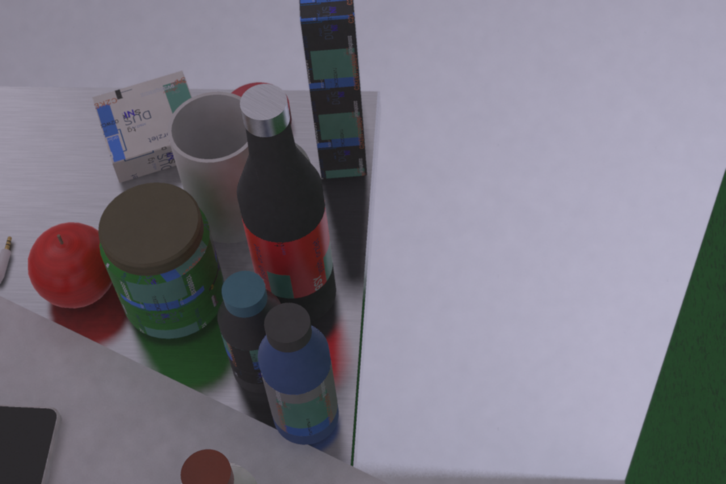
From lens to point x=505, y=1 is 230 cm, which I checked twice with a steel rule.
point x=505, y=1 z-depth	230 cm
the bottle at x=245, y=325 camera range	83.1 cm
